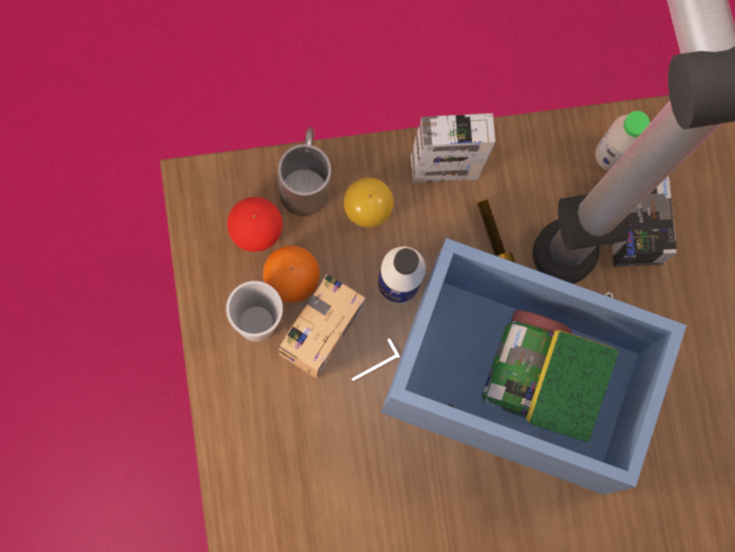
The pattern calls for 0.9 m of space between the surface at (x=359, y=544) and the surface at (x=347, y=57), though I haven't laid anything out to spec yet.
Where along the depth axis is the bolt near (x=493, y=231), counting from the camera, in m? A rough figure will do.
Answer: 1.8 m
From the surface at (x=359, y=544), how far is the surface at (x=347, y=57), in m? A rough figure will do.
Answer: 1.3 m
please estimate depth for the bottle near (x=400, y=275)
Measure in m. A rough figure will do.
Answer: 1.7 m
